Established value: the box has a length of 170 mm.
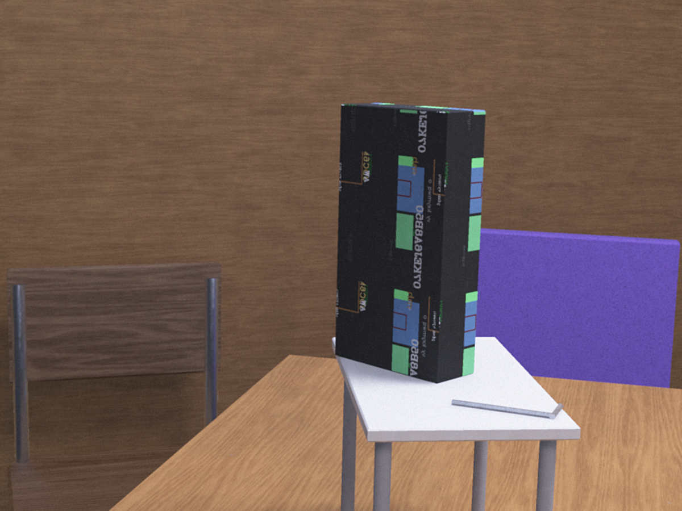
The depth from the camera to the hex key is 678 mm.
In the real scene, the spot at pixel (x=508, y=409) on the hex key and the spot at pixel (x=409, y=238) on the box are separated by 127 mm, point to point.
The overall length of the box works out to 170 mm.
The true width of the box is 96 mm.
